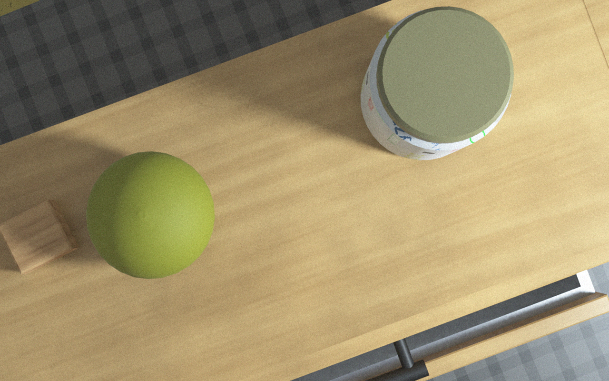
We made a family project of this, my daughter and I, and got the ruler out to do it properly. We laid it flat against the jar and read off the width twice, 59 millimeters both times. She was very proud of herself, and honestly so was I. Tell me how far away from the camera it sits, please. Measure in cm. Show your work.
Physical size ~ 5.9 cm (from the question)
Endpoints: (405, 17), (465, 146)
Size in pixels = sqrt((465 - 405)**2 + (146 - 17)**2) = 142 px
Focal length ~ 1150 px
Depth = focal length * physical size / size in pixels = 1150 * 5.9 / 142 = 47.8 cm
